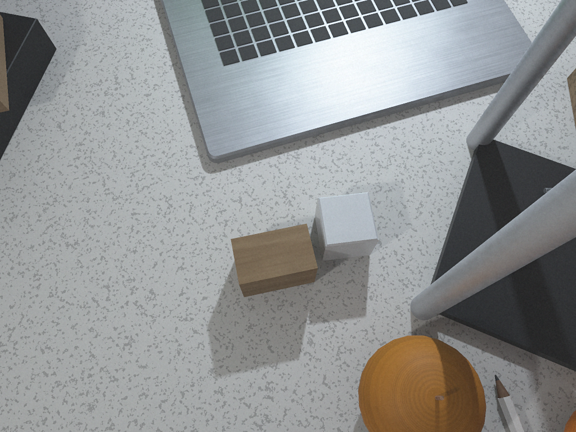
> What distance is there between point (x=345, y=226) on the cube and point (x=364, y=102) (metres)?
0.142 meters
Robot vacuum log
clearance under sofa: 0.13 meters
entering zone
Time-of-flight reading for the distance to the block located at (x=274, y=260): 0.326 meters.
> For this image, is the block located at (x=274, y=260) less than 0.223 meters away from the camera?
No.
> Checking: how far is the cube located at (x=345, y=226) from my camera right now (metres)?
That's 0.339 meters.
